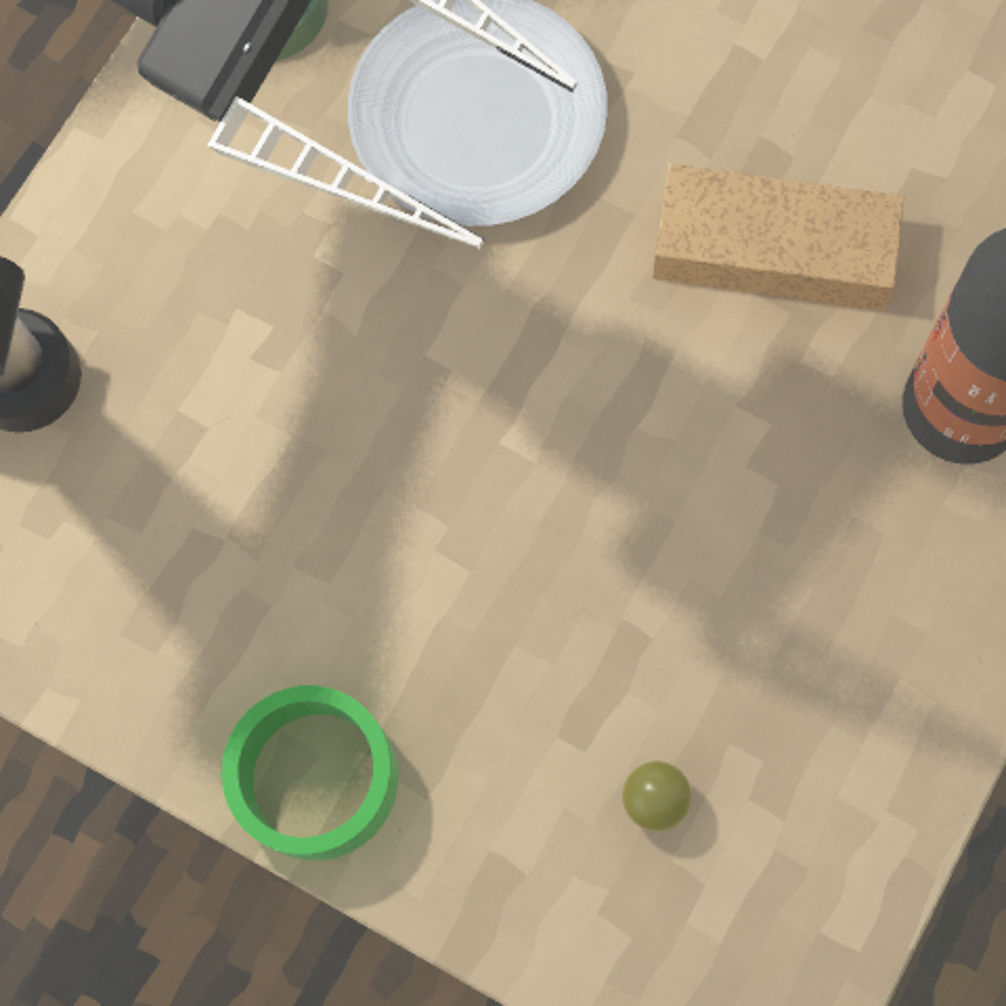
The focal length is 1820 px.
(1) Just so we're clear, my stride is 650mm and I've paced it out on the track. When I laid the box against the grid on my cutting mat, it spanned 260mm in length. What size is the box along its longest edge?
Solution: 260mm
